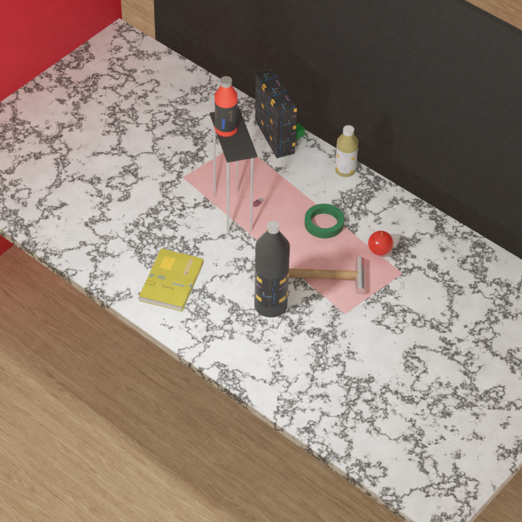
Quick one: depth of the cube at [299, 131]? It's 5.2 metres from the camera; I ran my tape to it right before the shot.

The stated value is 5.2 metres.

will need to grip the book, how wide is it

0.14 metres

